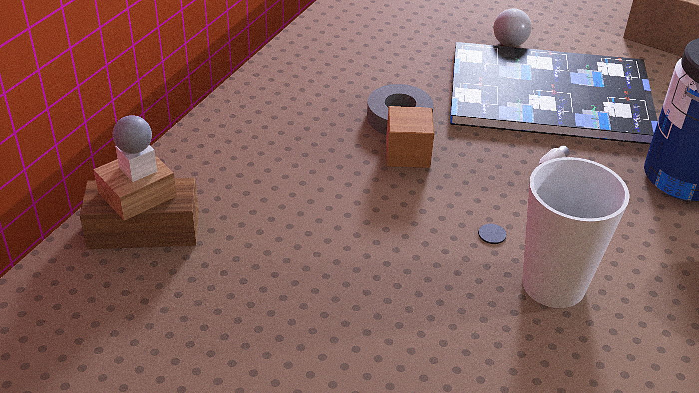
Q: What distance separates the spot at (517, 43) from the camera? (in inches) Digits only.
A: 39.7
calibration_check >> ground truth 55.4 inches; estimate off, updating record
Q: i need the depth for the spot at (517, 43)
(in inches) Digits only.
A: 55.4
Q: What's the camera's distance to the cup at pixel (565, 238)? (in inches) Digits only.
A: 36.6
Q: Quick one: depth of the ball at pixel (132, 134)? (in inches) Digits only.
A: 38.3
